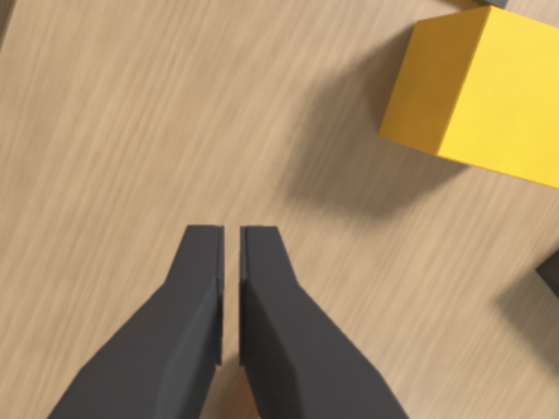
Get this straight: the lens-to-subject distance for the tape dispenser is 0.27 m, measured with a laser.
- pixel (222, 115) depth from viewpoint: 0.234 m
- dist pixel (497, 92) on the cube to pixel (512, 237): 0.122 m
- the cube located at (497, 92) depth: 0.194 m
